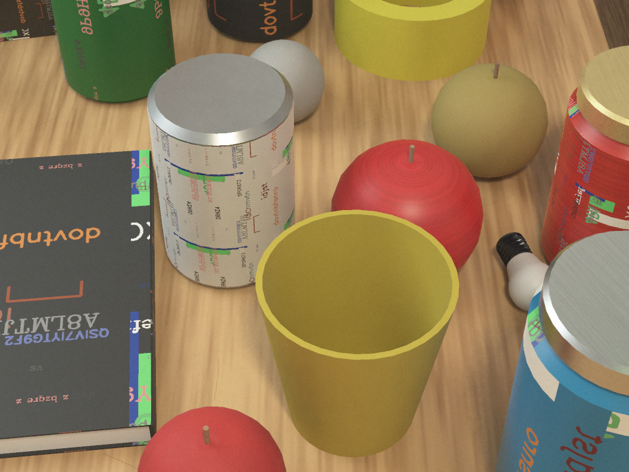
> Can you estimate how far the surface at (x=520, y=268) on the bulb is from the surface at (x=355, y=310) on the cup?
My estimate is 9.8 cm.
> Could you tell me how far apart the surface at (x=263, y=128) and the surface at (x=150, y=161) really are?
It comes to 14.3 cm.
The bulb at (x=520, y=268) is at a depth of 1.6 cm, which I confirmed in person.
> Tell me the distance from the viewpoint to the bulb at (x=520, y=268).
That 1.6 cm doesn't fit this picture. I'd estimate 59.2 cm.
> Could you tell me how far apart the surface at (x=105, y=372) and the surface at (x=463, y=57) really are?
Just about 34.1 cm.
